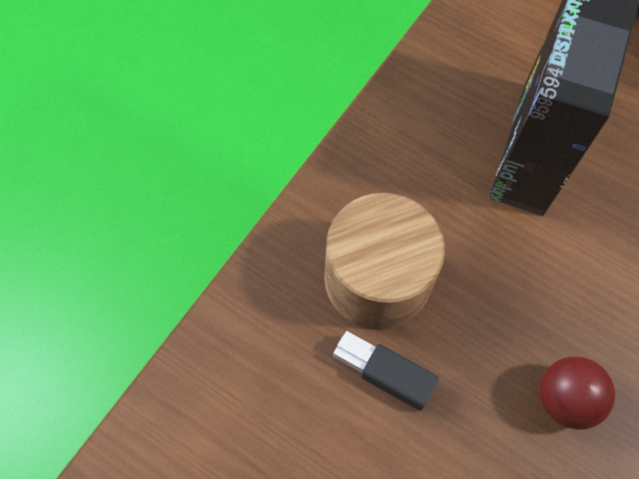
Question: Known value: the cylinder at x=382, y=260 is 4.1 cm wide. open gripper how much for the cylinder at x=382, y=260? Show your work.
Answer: True size = 4.1 cm (your figure)
Answer: 4.1 cm
